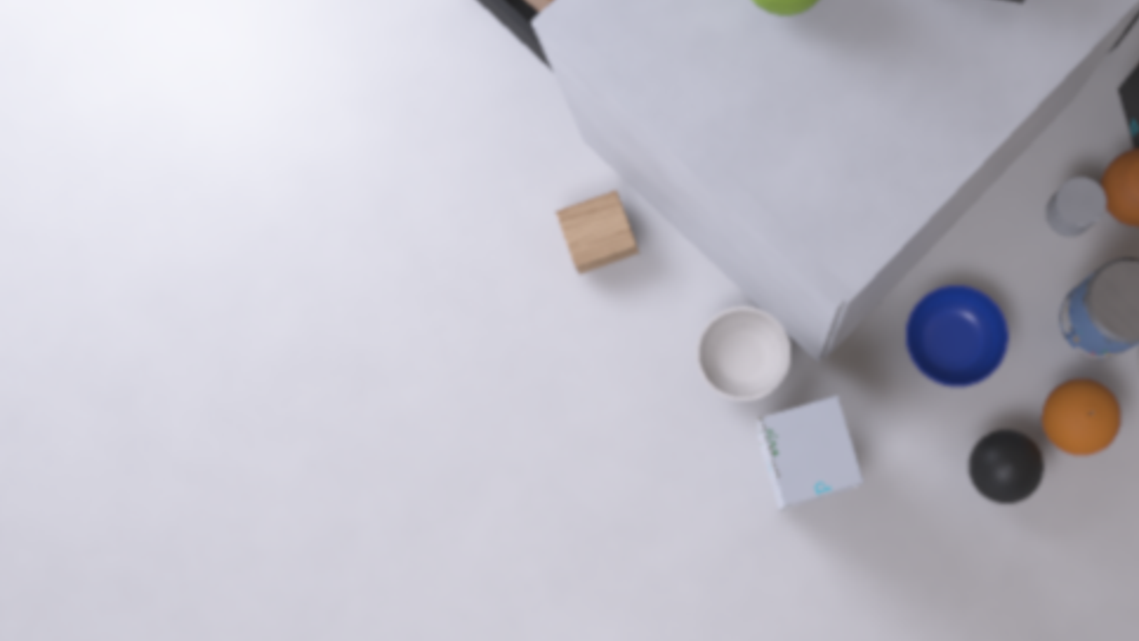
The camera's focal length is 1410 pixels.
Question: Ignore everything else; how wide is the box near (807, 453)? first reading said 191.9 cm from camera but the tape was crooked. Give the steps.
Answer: Depth ≈ 107.3 cm
Edge pixels: (768, 465), (849, 441)
Size in pixels = √((849 − 768)² + (465 − 441)²) = 84 px
Actual size = depth × size in pixels / focal length = 107.3 × 84 / 1410 = 6.4 cm
